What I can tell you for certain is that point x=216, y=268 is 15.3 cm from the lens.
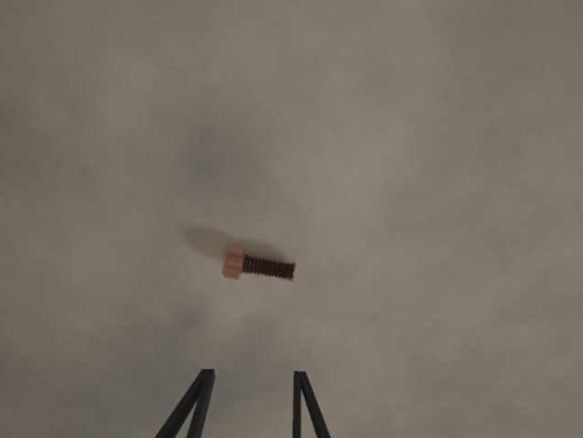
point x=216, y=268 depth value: 15.3 cm
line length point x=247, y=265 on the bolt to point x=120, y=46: 9.1 cm
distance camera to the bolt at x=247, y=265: 14 cm
